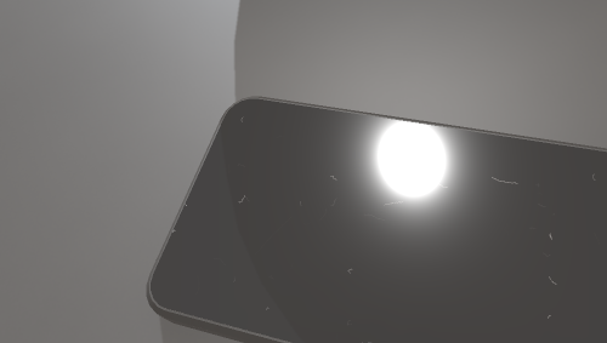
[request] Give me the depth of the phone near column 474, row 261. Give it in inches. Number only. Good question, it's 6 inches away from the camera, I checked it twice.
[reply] 6
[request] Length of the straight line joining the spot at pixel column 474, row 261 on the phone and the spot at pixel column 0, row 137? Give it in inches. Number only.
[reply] 6.3
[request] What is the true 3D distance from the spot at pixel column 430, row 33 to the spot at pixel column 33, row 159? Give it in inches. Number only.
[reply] 5.2
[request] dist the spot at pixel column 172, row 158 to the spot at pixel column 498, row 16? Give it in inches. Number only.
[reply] 4.3
